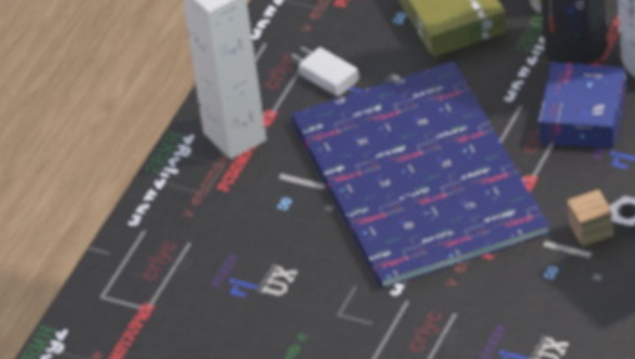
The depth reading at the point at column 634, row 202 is 3.9 metres.
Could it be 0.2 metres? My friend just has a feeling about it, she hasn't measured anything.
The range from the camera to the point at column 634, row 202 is 3.9 metres.
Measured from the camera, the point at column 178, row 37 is 5.2 metres away.
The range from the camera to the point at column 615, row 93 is 3.9 metres.
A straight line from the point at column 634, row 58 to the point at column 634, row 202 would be 0.2 metres long.
